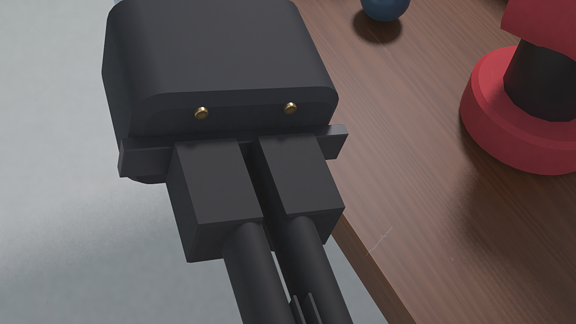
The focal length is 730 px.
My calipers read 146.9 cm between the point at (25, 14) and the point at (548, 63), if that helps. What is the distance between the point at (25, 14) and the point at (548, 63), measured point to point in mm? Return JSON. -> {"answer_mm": 1469}
